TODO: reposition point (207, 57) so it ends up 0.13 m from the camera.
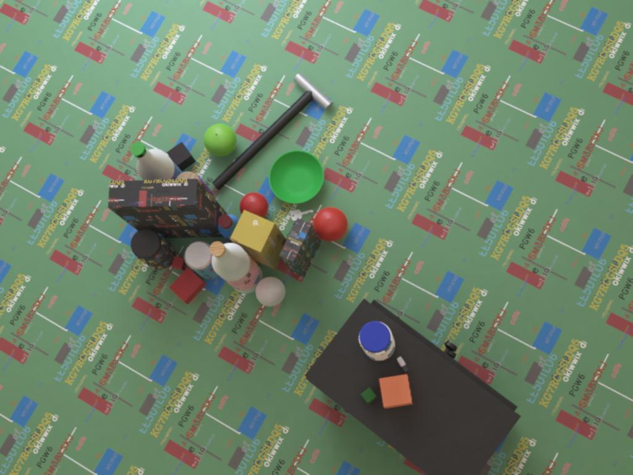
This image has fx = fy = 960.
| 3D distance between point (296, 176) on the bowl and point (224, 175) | 0.17 m |
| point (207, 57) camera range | 2.35 m |
